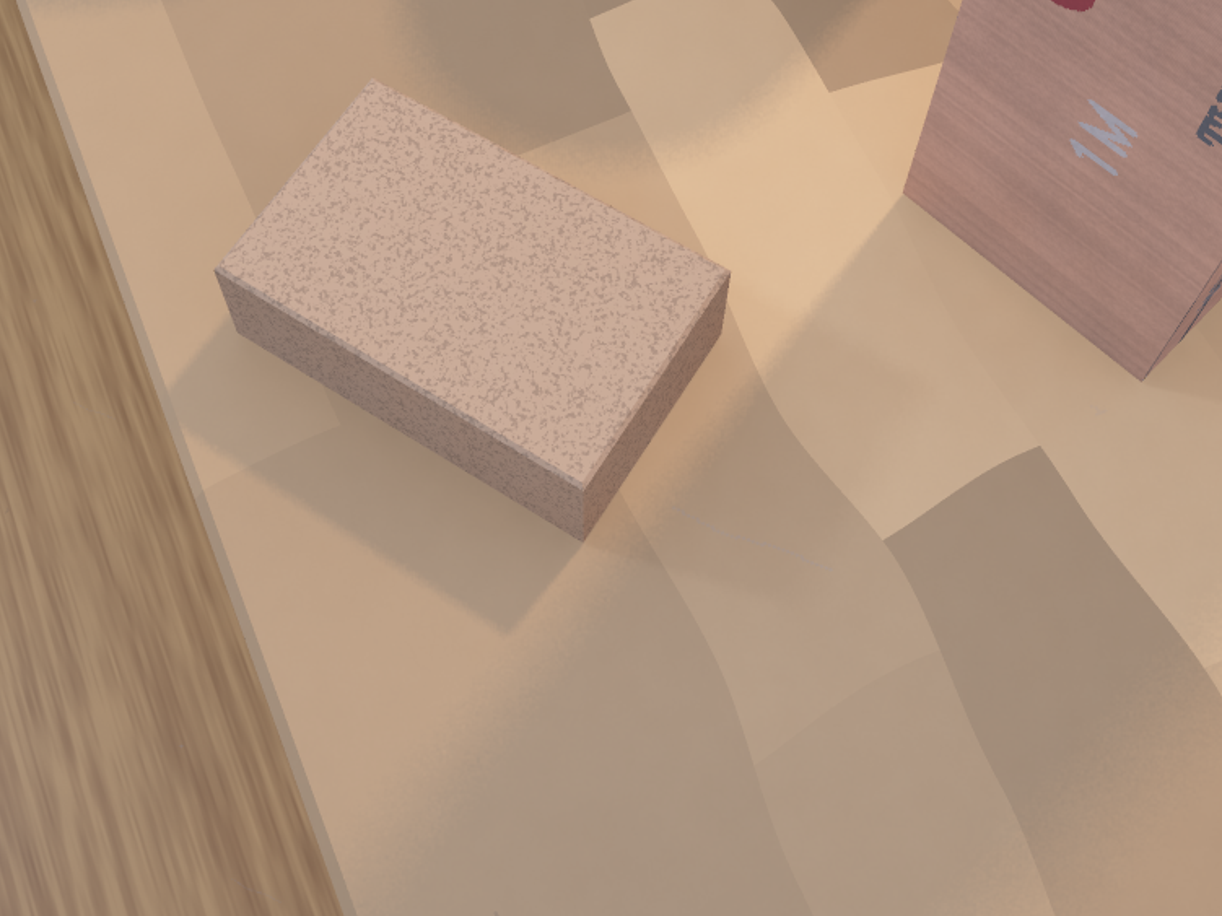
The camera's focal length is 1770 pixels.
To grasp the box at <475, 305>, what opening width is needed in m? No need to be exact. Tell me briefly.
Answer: 0.05 m, roughly.
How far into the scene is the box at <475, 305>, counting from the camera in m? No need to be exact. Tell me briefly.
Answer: Its depth is about 0.29 m.
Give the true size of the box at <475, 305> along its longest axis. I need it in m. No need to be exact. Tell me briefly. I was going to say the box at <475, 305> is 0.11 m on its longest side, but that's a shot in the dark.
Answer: It comes to about 0.08 m.
